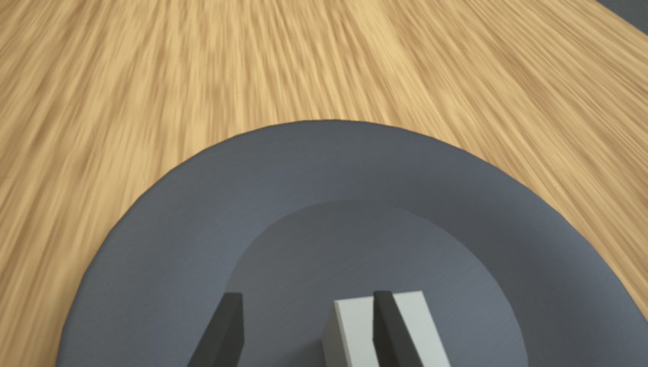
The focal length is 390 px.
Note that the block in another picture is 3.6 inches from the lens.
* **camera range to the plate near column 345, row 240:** 8 inches.
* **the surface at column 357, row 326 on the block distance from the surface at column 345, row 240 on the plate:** 3 inches.
